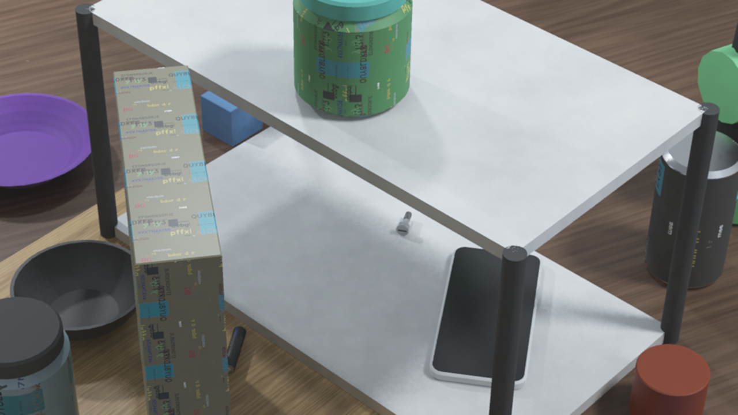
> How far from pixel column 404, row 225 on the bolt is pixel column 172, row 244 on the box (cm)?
43.1 centimeters
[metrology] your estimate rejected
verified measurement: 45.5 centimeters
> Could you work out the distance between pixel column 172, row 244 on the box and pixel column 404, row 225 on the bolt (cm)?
45.5 centimeters
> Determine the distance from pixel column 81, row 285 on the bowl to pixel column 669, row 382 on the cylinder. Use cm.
50.7 centimeters
